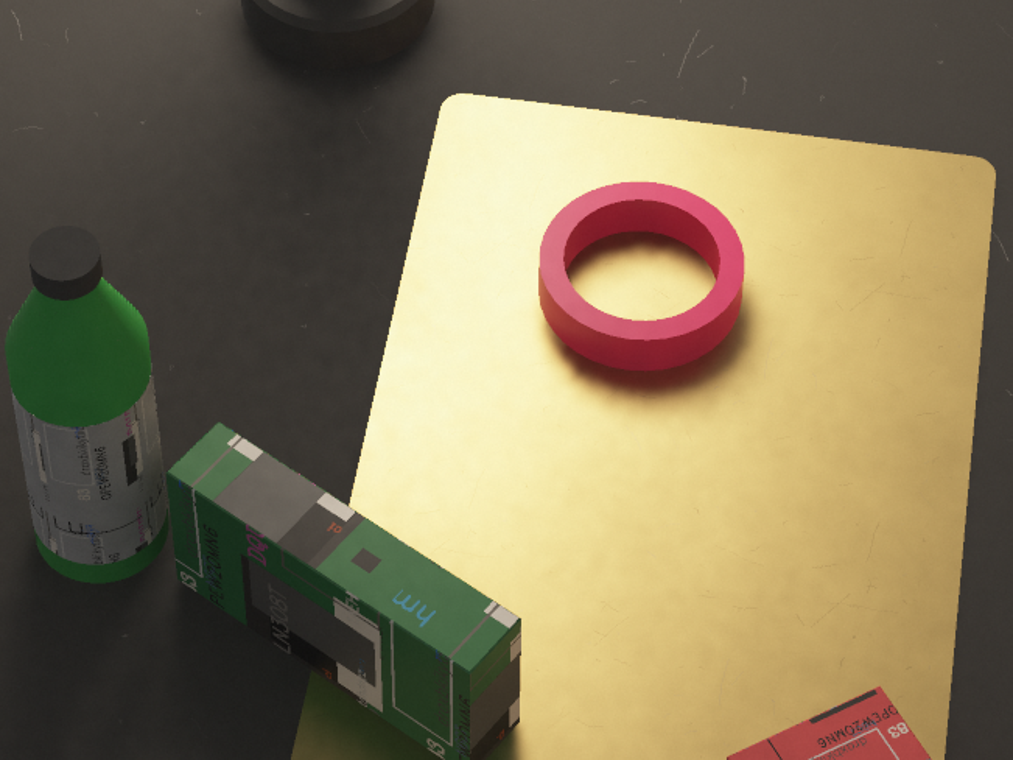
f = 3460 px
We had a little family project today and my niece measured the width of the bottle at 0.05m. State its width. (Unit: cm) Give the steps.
True size ≈ 5.0 cm (as stated)
There's nothing to calculate: the width is 5.0 cm.
